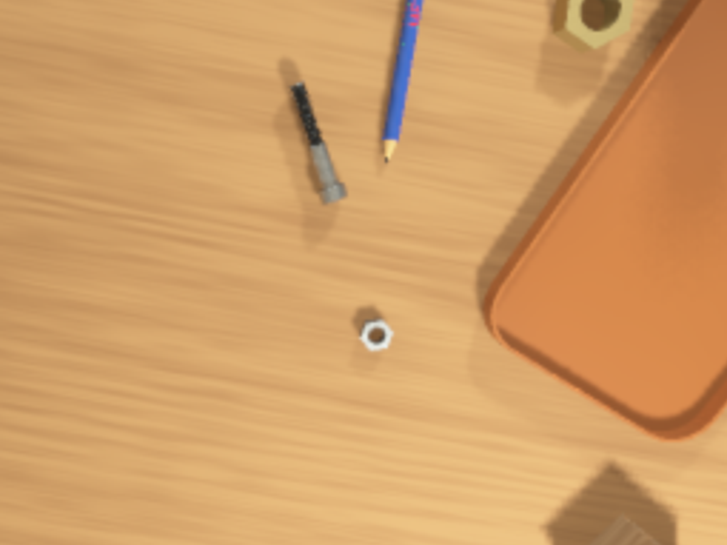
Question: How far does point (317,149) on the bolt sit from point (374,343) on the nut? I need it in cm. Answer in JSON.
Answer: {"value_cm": 11.4}

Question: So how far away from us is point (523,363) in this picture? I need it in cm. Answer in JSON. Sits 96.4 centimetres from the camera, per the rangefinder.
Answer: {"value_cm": 96.4}

